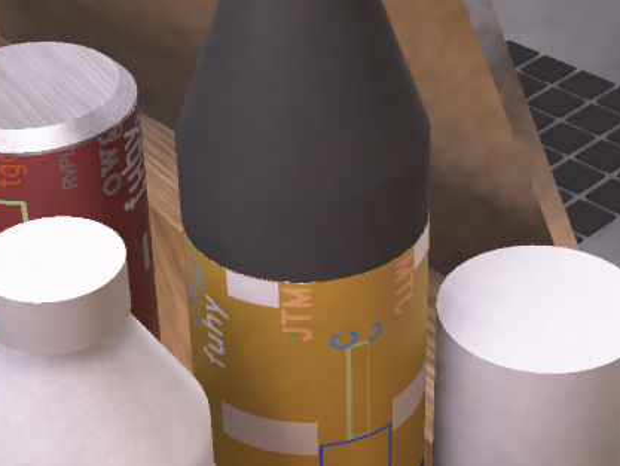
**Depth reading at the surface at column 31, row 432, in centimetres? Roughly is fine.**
I'd estimate 33 cm.

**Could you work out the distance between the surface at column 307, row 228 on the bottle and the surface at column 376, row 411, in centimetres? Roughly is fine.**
Just about 6 cm.

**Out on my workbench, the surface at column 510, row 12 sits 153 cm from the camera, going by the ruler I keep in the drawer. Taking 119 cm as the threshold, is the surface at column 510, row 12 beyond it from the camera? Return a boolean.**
true

